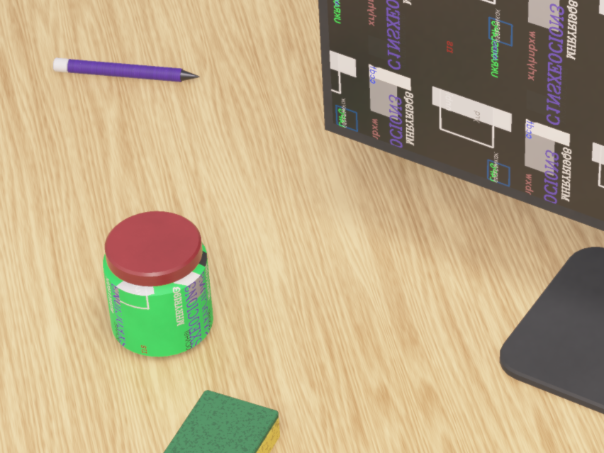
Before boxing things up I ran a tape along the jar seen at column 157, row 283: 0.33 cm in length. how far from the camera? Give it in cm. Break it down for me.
0.33 cm can't be right, so I'll go by the picture.
True size: about 11.8 cm
Edge pixels: (150, 211), (164, 355)
Apparent size = sqrt((164 - 150)^2 + (355 - 211)^2) = 145 px
Focal length: about 2370 px
Depth = focal length * true size / apparent size = 2370 * 11.8 / 145 = 192.9 cm
